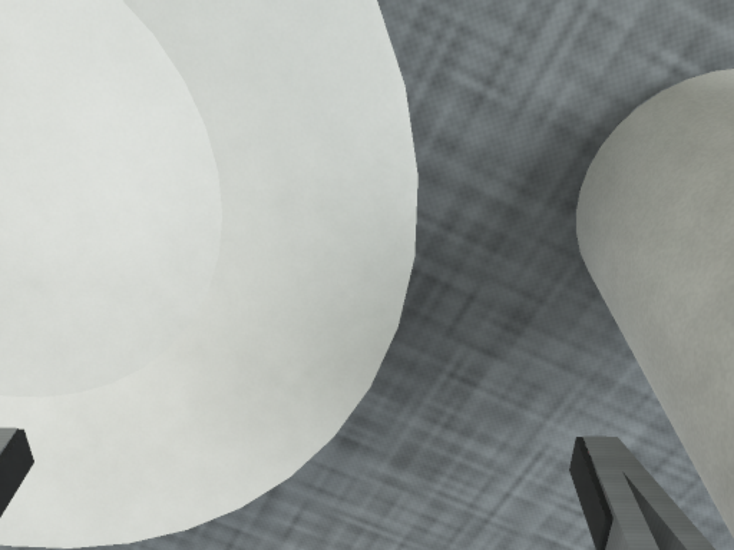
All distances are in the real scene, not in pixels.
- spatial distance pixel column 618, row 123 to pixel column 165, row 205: 11.3 centimetres
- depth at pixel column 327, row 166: 15.7 centimetres
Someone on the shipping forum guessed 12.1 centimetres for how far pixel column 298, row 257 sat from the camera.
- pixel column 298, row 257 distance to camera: 17 centimetres
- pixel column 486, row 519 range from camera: 22.3 centimetres
